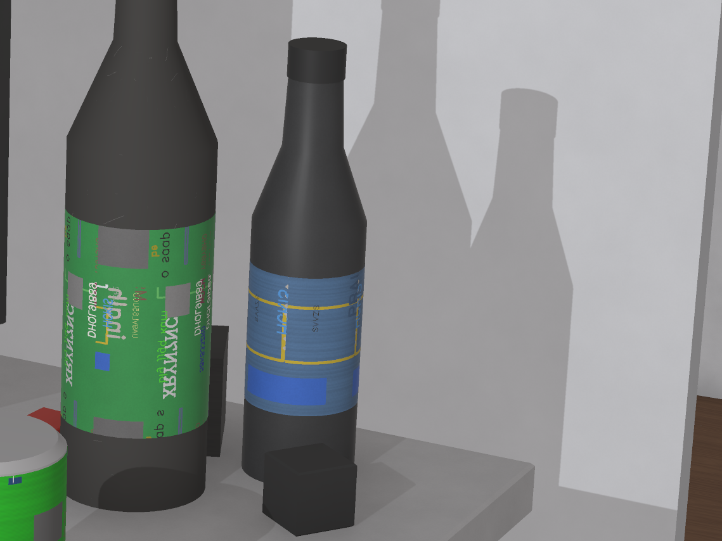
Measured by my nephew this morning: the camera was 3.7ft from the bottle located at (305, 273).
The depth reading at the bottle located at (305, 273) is 3.7ft.
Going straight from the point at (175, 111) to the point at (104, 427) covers 0.4ft.
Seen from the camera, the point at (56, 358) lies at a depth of 4.9ft.
